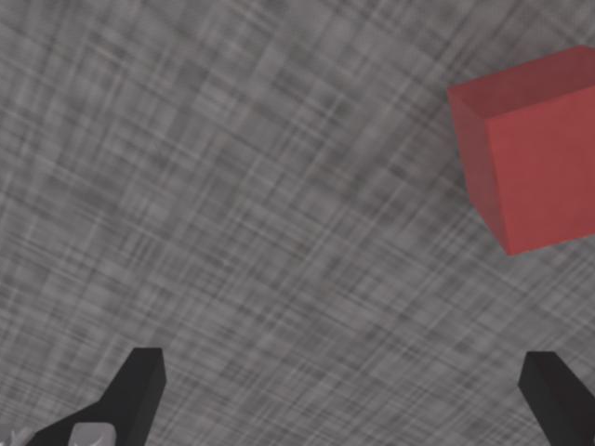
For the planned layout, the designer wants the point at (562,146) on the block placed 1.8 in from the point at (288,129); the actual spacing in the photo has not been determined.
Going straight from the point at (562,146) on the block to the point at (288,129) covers 2.4 in.
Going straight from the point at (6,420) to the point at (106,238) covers 3.5 in.
